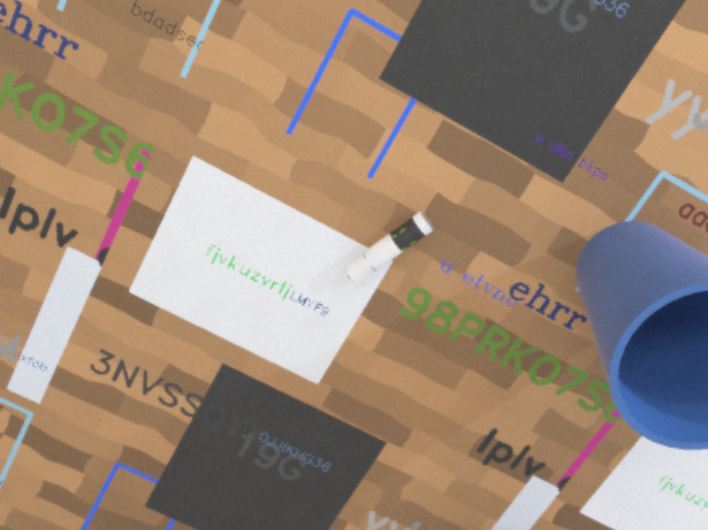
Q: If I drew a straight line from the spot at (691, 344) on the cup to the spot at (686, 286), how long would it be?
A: roughly 79 mm
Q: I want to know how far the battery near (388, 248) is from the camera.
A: That's 346 mm.
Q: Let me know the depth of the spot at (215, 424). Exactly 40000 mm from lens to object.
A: 40000 mm can't be right. It looks like about 396 mm.
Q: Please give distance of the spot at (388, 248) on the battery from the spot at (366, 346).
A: The distance is about 58 mm.
